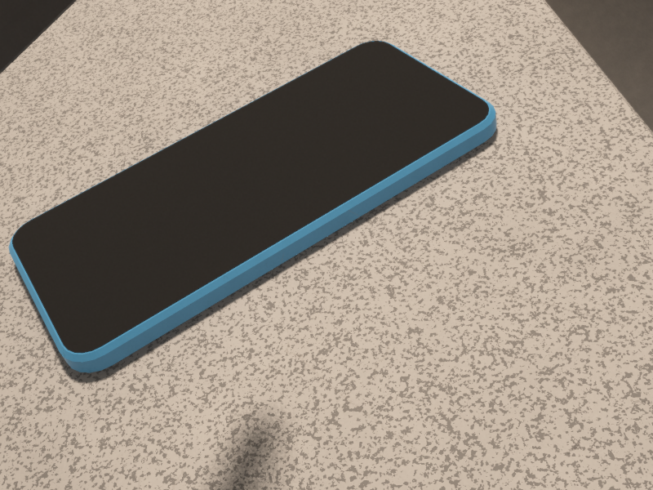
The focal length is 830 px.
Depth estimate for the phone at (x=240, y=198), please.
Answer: 10.4 inches
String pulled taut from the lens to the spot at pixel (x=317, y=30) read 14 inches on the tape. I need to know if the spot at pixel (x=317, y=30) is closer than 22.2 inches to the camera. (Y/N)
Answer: Y
